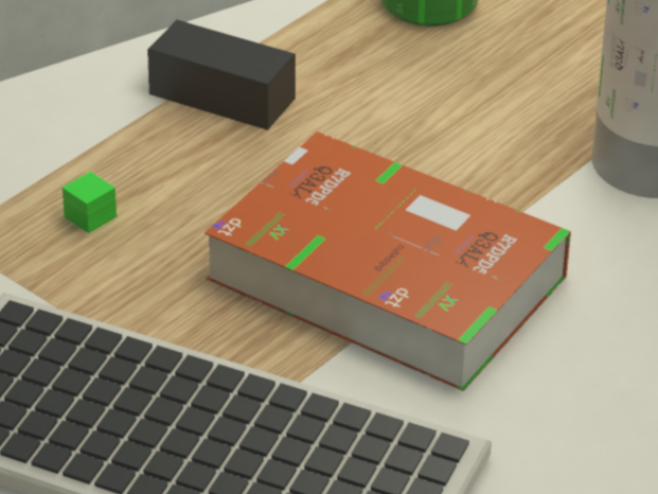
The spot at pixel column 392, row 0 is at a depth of 1.62 metres.
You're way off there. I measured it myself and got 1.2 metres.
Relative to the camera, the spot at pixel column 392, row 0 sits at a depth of 1.2 metres.
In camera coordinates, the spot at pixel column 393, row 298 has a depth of 1 metre.
